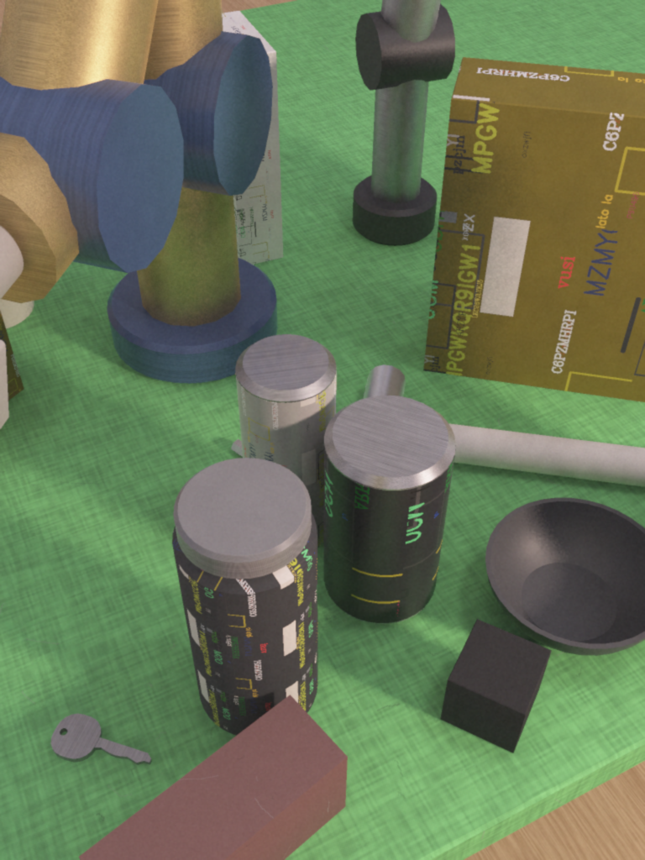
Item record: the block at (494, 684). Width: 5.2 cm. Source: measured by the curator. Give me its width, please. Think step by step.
Actual size ≈ 5.2 cm (as stated)
There's nothing to calculate: the width is 5.2 cm.
